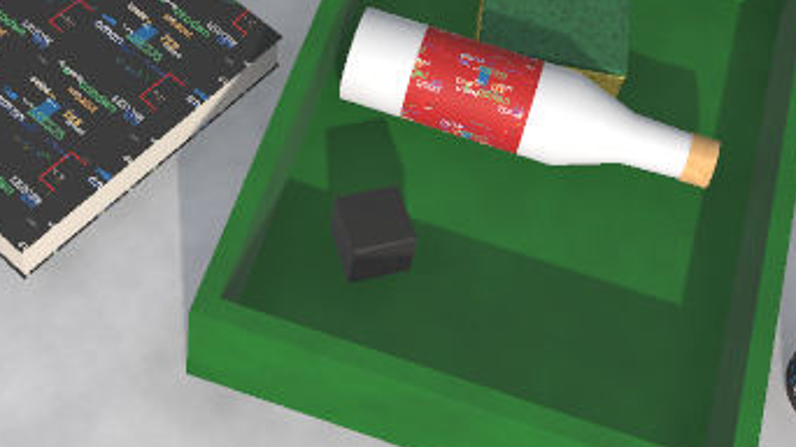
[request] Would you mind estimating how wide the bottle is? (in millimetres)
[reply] about 57 mm
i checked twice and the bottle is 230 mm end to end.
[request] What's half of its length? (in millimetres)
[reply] 115 mm
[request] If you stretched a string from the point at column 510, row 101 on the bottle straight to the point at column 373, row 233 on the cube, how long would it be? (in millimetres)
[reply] about 120 mm
